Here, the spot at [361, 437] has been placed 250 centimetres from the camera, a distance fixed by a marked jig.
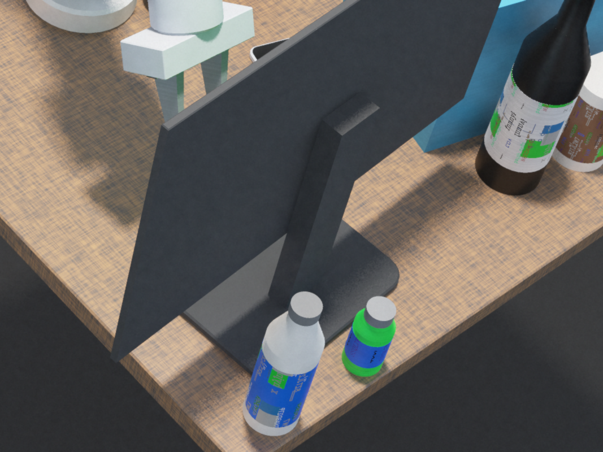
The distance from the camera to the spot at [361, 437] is 250 centimetres.
